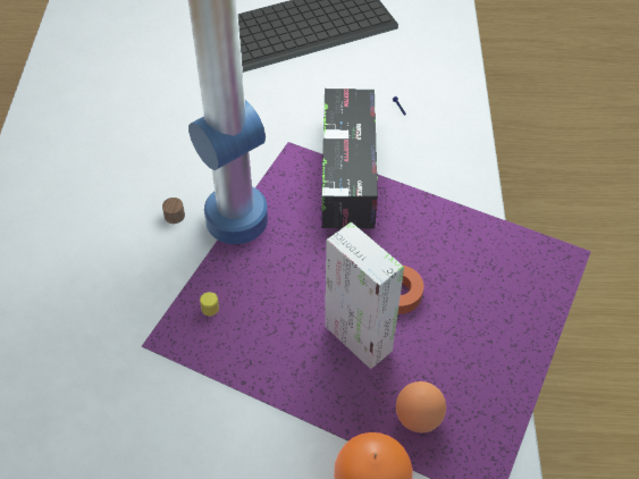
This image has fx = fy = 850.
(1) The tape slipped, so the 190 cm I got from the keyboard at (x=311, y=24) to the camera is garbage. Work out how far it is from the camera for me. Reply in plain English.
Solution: I'd say 139.2 cm.
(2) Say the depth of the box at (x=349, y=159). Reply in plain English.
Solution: About 113.4 cm.
